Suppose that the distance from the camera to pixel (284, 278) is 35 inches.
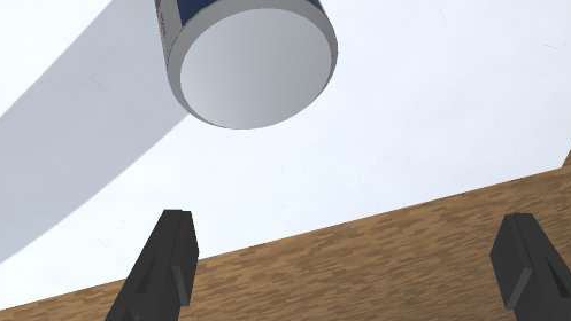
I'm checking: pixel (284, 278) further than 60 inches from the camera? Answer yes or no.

No

